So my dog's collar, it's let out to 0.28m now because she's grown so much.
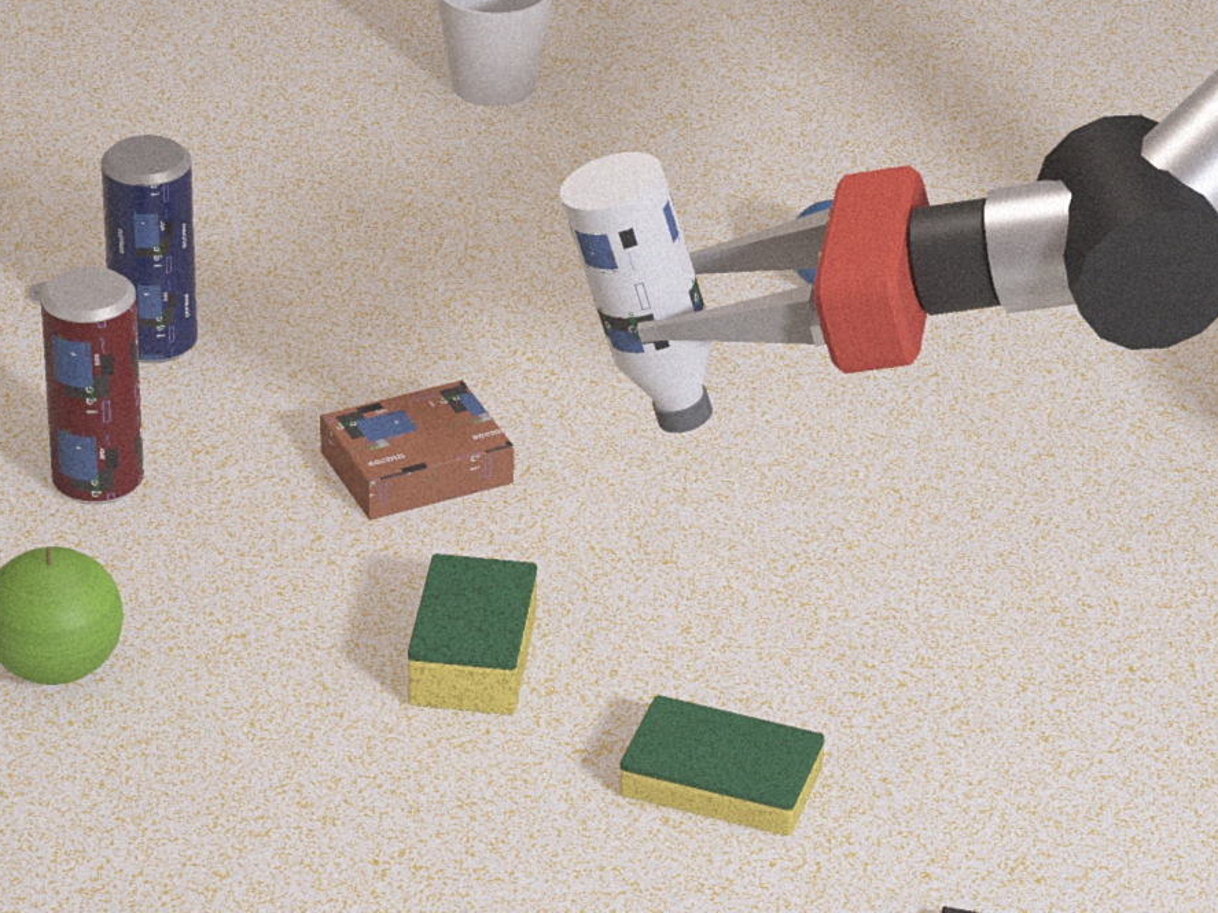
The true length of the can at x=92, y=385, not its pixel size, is 0.14m.
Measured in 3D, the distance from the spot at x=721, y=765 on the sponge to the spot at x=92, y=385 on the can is 0.43m.
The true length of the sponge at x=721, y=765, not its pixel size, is 0.1m.
